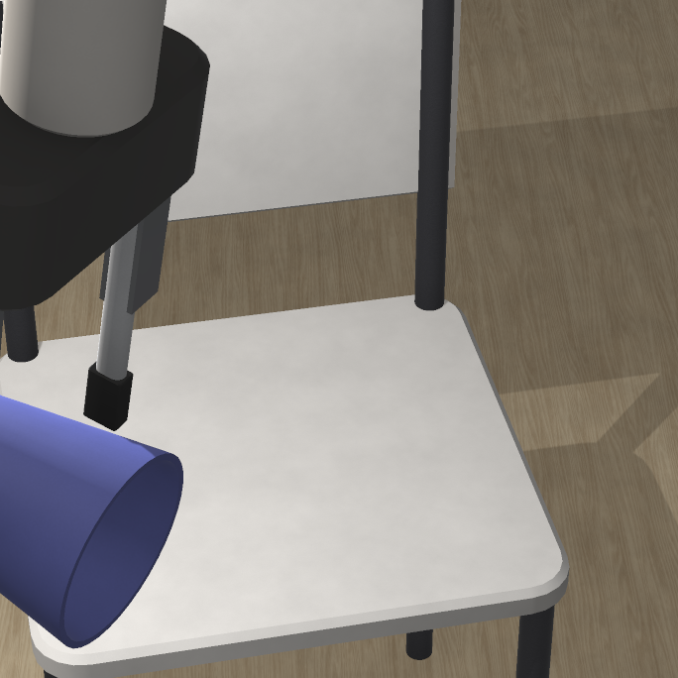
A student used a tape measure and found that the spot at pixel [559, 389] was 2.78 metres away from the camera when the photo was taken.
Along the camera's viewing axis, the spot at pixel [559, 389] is 2.78 metres out.
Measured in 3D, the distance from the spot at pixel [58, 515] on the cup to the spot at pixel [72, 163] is 0.16 metres.
